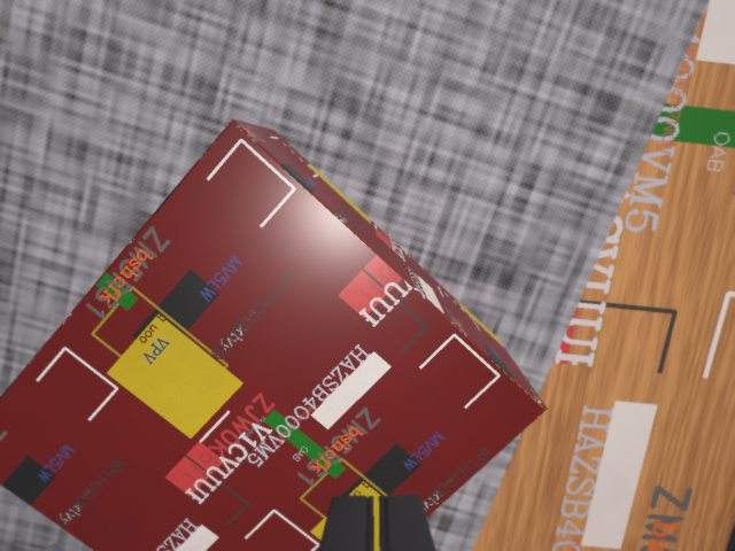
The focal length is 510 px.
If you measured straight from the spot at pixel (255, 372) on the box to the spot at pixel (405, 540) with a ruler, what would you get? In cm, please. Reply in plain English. The segment joining the spot at pixel (255, 372) on the box and the spot at pixel (405, 540) has a length of 10.1 cm.
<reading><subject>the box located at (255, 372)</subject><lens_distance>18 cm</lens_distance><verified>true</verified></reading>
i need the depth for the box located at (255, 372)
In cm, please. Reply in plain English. The camera is separated from the box located at (255, 372) by 18 cm.
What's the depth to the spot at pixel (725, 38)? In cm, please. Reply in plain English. The spot at pixel (725, 38) is at a depth of 22.6 cm.
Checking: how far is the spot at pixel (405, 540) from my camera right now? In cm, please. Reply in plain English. The z-distance from the camera to the spot at pixel (405, 540) is 9.4 cm.
